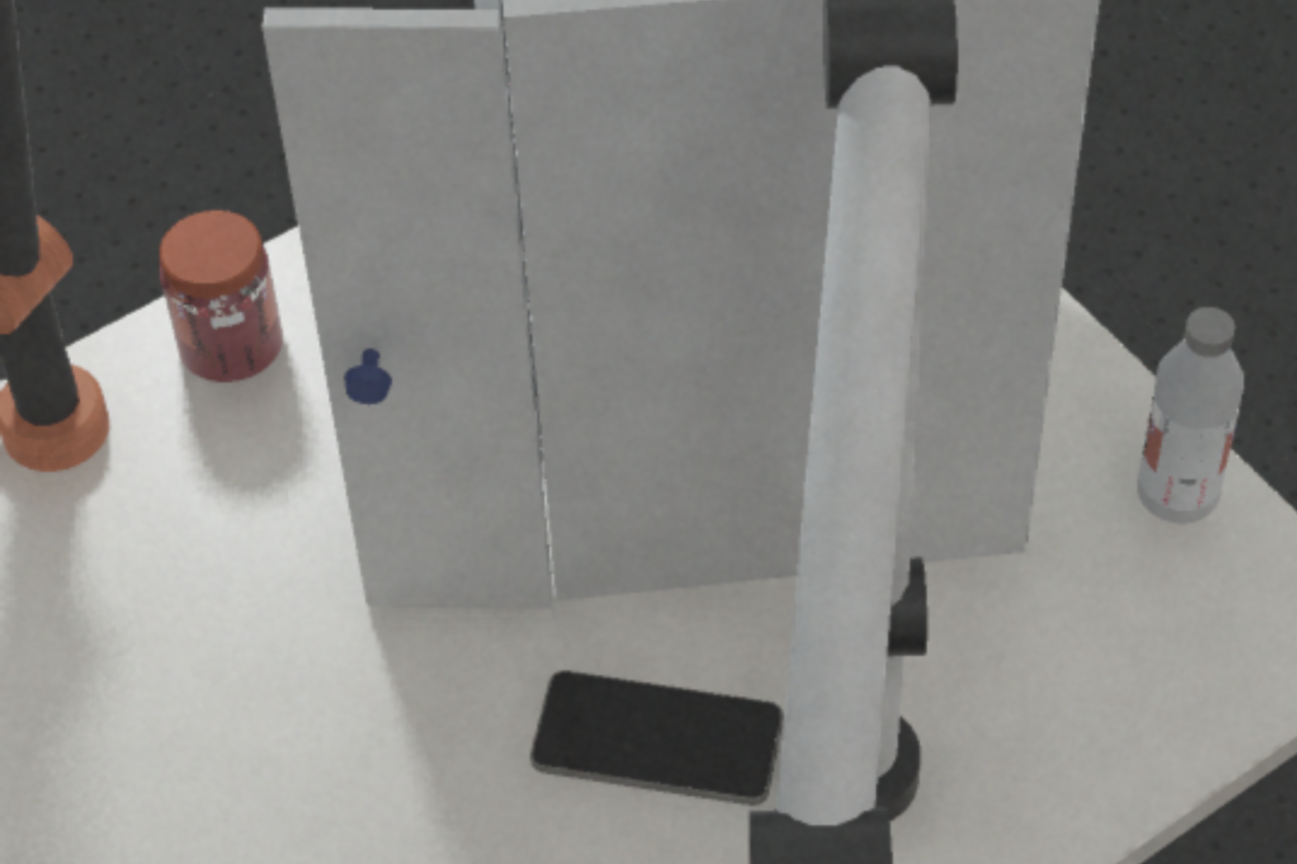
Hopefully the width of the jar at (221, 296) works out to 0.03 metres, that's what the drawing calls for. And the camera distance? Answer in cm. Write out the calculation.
True size ~ 7.1 cm
Endpoints: (167, 309), (271, 284)
Size in pixels = sqrt((271 - 167)**2 + (309 - 284)**2) = 107 px
Focal length ~ 2950 px
Depth = focal length * true size / size in pixels = 2950 * 7.1 / 107 = 195.7 cm
